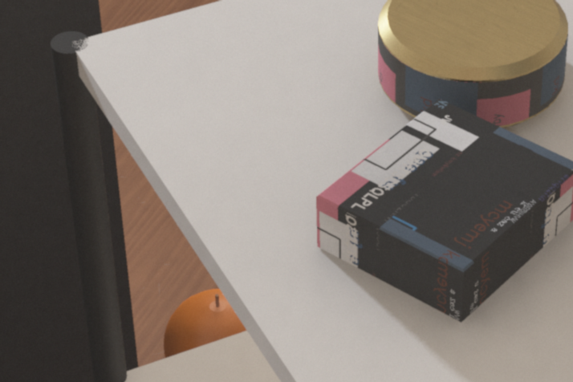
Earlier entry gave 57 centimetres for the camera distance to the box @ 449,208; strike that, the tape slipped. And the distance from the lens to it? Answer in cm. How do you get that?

Physical size ≈ 8.1 cm
Edge pixels: (362, 160), (537, 252)
Size in pixels = √((537 - 362)² + (252 - 160)²) = 198 px
Focal length ≈ 2010 px
Distance = focal length × physical size / size in pixels = 2010 × 8.1 / 198 = 82.2 cm
